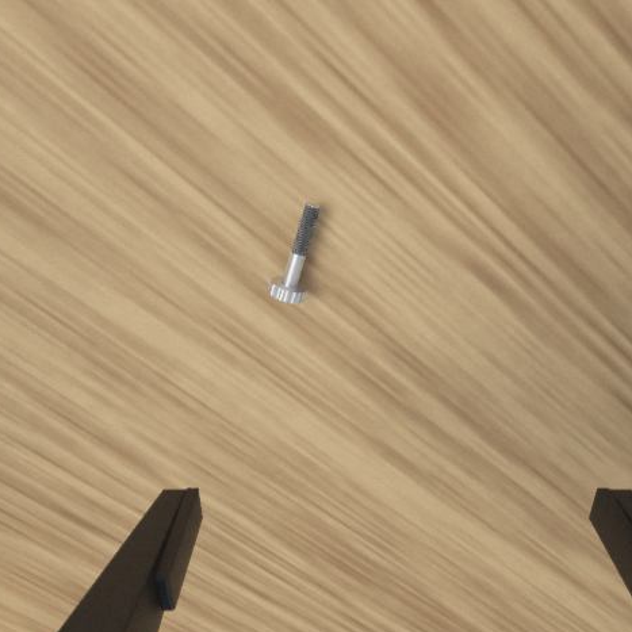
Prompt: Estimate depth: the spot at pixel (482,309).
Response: Approximately 17.7 centimeters.

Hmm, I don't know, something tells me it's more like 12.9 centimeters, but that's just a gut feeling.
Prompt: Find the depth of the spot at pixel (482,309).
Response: Approximately 17.7 centimeters.

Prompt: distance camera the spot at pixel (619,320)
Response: Approximately 17.6 centimeters.

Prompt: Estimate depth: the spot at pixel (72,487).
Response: Approximately 21.4 centimeters.

